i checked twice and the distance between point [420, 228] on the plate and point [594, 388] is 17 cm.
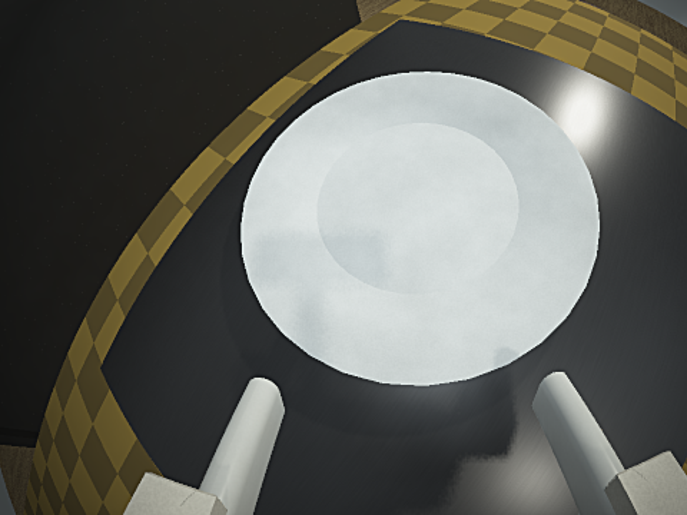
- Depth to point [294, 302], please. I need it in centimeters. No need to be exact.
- 21 cm.
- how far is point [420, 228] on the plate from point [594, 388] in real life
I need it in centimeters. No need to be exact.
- 17 cm.
